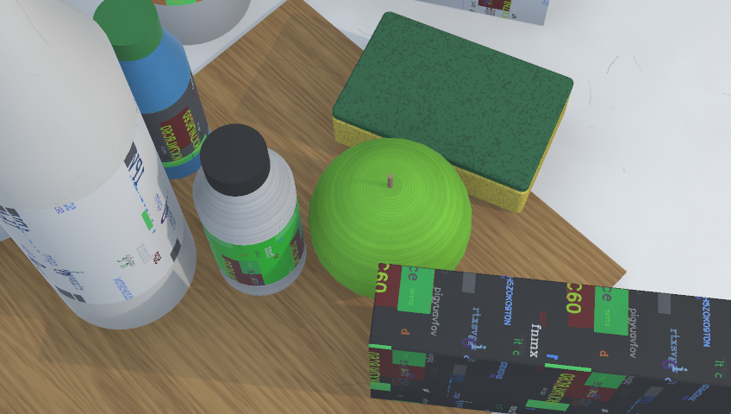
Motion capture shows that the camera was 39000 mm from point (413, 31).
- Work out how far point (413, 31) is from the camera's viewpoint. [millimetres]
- About 585 mm, going by the photo. Is 39000 mm a typo?
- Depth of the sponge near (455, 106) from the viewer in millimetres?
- 564 mm.
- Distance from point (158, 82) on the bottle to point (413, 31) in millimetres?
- 156 mm.
